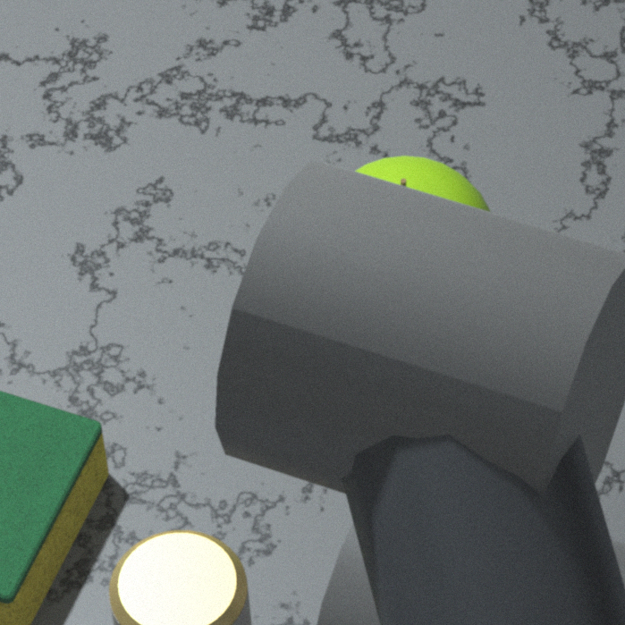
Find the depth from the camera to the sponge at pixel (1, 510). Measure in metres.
Approximately 1.448 meters
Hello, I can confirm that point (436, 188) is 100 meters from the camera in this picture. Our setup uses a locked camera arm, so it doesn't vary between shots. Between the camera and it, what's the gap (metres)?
Roughly 1.497 meters. The 100 meters figure must have the wrong number or unit.
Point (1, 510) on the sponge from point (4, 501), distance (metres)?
Approximately 0.005 meters
